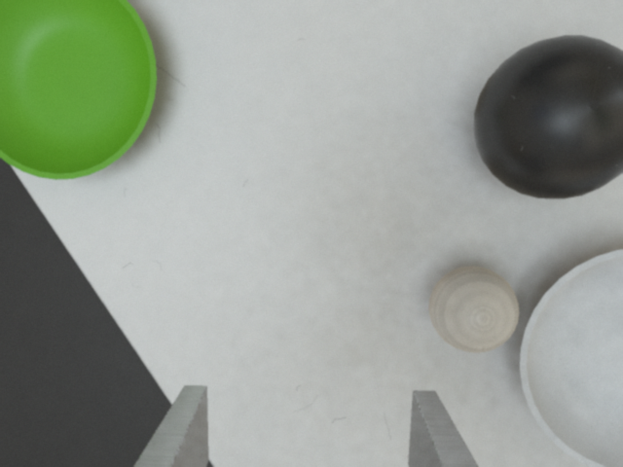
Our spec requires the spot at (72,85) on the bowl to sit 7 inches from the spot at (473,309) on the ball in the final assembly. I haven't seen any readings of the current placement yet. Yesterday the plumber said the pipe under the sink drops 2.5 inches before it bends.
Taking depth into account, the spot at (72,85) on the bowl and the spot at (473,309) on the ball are 9 inches apart.
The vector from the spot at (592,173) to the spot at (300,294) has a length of 6 inches.
